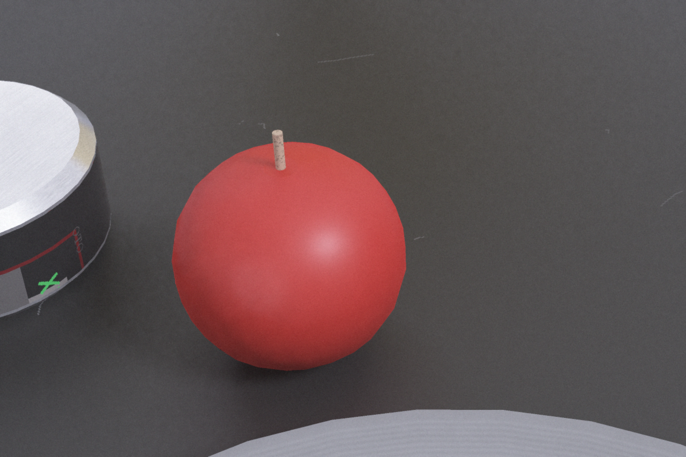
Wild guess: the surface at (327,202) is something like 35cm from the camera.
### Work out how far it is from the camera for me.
31cm

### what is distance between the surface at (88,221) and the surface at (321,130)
10cm

